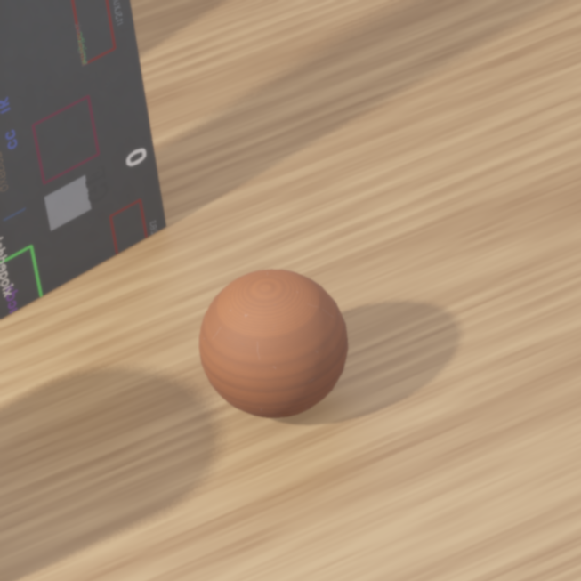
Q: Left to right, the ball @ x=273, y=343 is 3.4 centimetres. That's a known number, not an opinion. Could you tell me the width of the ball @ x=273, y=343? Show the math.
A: Actual size = 3.4 cm (your figure)
There's nothing to calculate: the width is 3.4 cm.
